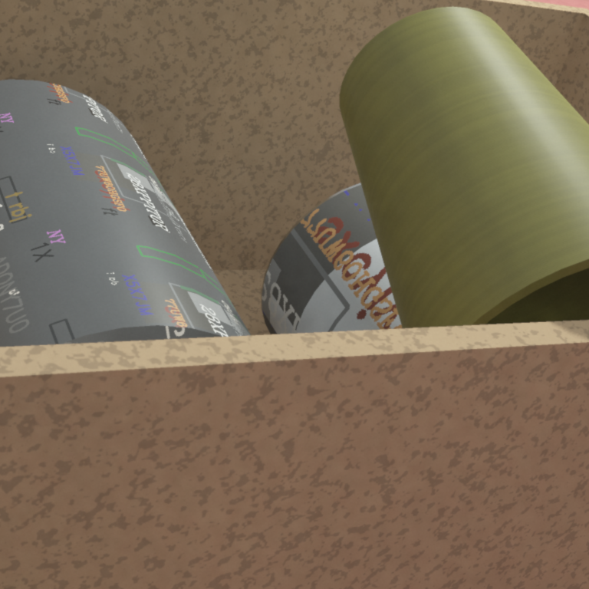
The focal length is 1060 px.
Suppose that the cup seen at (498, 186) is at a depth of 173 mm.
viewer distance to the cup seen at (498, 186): 173 mm
